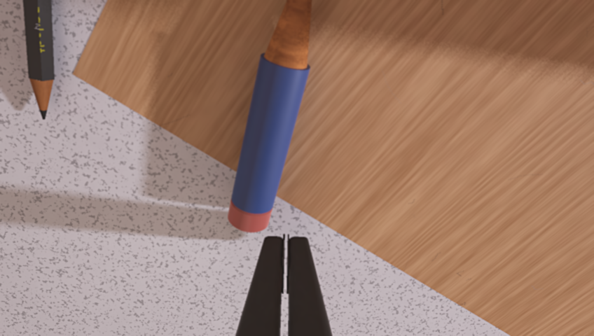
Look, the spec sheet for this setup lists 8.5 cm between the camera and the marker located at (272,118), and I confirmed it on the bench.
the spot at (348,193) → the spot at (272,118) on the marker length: 3.4 cm.
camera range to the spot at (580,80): 9.3 cm.
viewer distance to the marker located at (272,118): 8.5 cm.
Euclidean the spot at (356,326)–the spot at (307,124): 7.4 cm.
